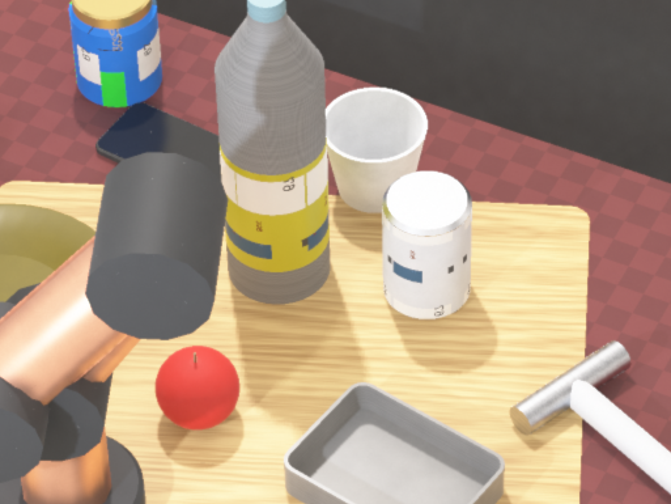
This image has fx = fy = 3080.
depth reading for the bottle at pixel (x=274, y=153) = 2.48 metres
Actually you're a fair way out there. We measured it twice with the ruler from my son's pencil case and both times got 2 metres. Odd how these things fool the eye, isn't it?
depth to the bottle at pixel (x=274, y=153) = 2 metres
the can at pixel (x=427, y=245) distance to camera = 2.04 metres
